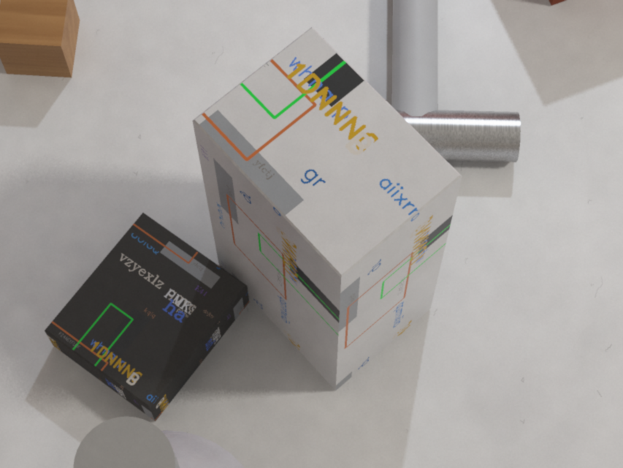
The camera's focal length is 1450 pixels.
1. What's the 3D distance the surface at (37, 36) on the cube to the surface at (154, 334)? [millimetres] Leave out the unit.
178
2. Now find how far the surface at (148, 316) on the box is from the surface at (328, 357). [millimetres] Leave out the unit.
95
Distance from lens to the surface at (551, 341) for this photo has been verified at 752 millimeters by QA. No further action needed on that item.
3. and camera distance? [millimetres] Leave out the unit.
752
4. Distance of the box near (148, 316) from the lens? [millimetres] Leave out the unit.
728
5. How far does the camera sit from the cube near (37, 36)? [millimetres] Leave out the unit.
776
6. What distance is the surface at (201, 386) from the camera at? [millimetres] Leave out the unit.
744
